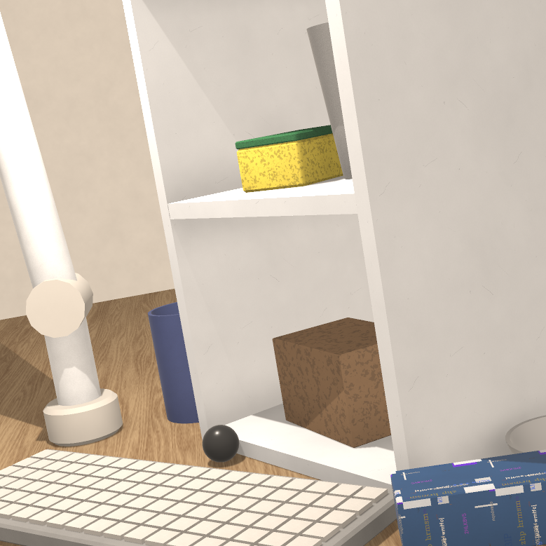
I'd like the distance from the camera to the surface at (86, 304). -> 90.2 cm
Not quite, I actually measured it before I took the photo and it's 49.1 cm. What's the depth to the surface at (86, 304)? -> 49.1 cm
